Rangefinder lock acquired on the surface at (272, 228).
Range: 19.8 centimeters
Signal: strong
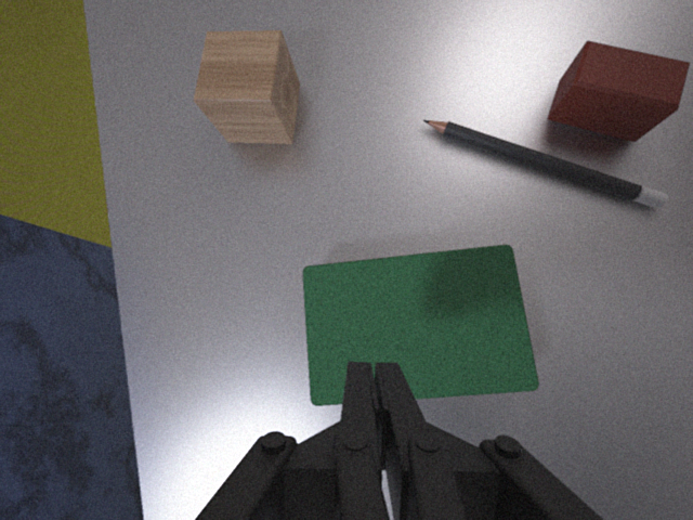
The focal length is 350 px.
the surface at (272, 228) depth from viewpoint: 19.8 centimeters
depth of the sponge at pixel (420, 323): 15.4 centimeters
